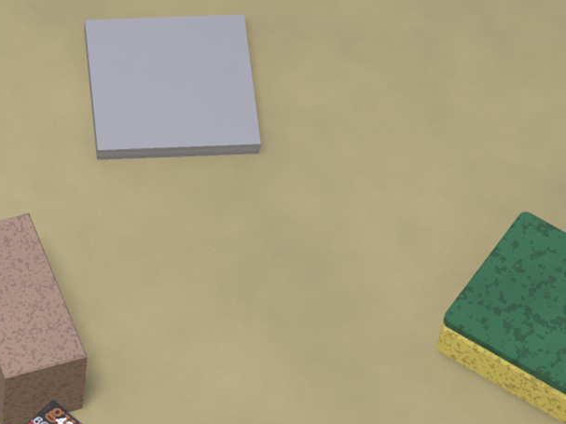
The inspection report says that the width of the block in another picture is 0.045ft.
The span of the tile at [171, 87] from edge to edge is 0.2ft.
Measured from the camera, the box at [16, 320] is 4.4ft away.
